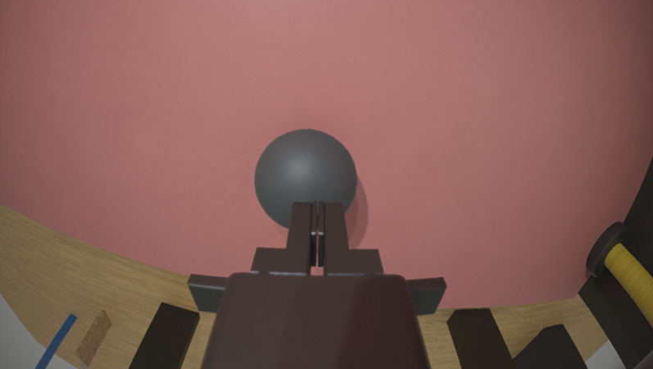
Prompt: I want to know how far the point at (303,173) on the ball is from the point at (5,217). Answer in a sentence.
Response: Going straight from the point at (303,173) on the ball to the point at (5,217) covers 276.6 cm.

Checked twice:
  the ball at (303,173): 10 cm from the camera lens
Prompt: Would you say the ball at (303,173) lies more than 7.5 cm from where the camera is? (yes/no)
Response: Yes

